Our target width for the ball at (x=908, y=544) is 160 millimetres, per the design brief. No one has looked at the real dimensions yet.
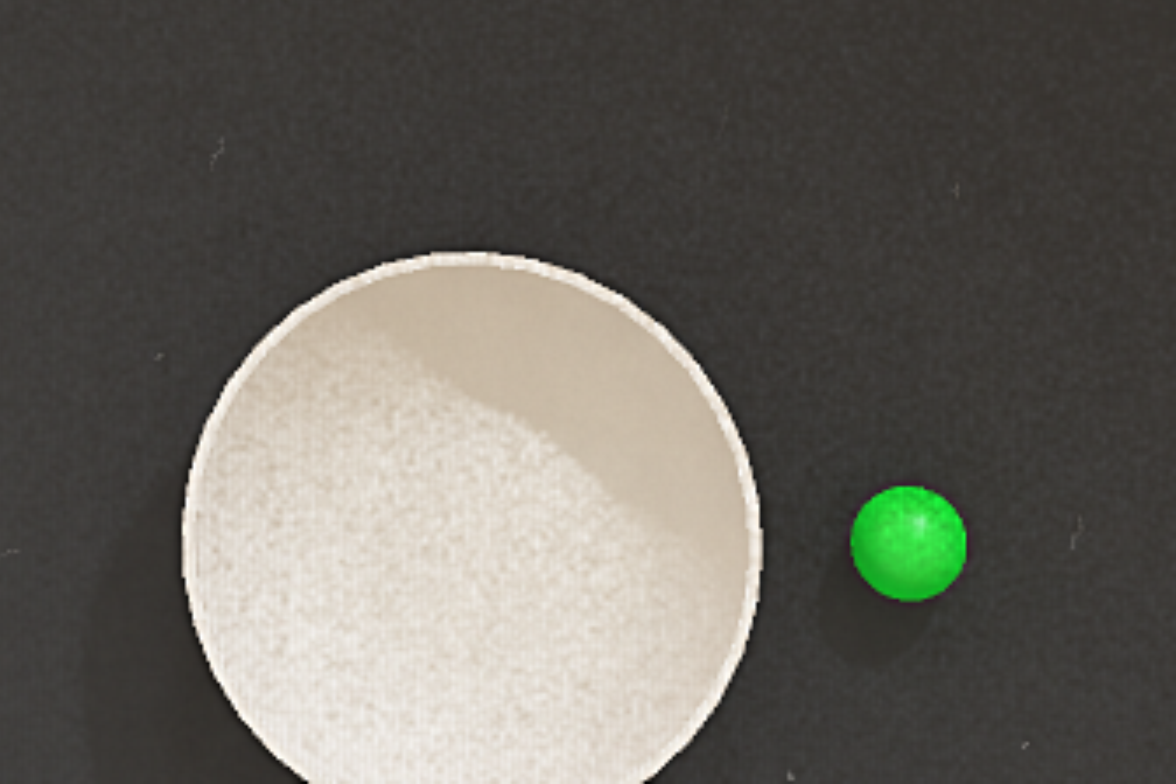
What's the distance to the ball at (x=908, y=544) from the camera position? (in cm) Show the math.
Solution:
True size ~ 2.7 cm
Endpoints: (852, 544), (964, 544)
Size in the image = 964 - 852 = 112 px
Focal length ~ 3800 px
Distance = focal length * true size / size in the image = 3800 * 2.7 / 112 = 91.6 cm
